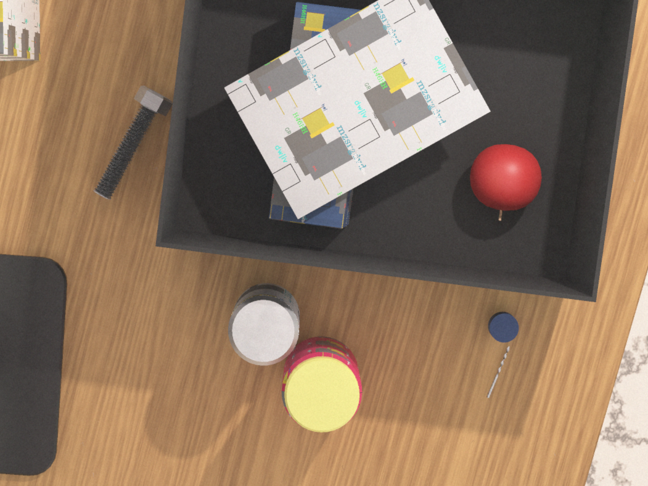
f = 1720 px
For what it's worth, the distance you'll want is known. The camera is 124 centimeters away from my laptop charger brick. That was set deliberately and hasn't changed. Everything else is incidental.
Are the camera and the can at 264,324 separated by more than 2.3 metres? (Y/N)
N.
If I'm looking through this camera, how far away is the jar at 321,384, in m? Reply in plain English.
Somewhere near 1.59 metres.
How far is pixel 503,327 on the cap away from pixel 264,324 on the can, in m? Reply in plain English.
roughly 0.26 metres
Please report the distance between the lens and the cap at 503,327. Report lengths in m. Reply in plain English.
About 1.7 metres.
